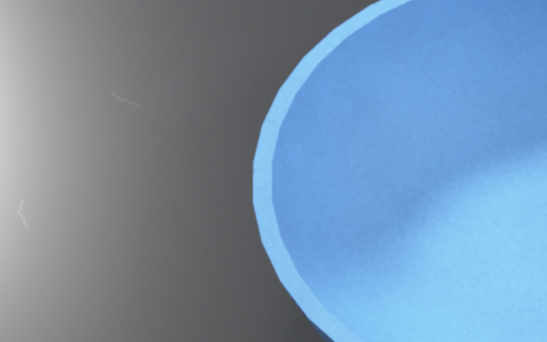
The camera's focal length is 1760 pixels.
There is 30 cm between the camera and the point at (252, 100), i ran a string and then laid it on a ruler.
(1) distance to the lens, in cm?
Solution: 30
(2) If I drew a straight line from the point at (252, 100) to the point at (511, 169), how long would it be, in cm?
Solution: 4.7
